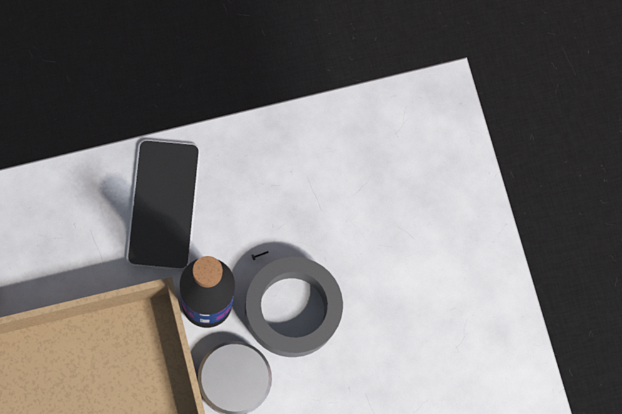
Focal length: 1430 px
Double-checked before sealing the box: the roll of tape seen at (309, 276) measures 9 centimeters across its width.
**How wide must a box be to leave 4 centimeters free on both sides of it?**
Going by the figure you gave, it's 17 centimeters.

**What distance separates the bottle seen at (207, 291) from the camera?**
The depth is 120 centimeters.

